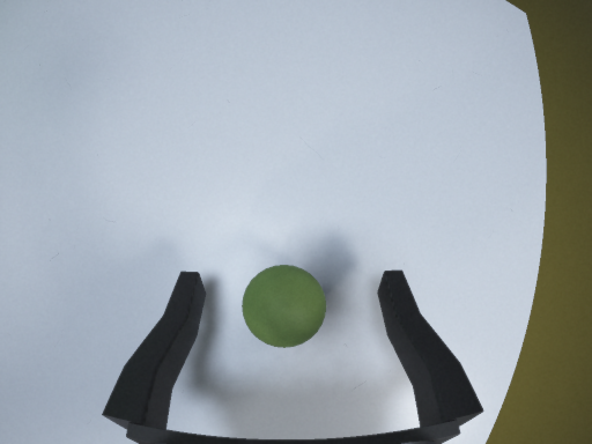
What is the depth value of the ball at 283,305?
Maybe 0.122 m.
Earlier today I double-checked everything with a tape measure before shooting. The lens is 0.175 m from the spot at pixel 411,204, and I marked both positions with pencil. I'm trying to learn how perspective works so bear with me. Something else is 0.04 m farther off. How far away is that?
Going by the figure you gave, it's 0.215 m.
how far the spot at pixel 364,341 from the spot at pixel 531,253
0.138 m
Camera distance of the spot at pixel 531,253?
The depth is 0.173 m.
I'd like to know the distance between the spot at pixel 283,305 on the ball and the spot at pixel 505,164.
0.188 m
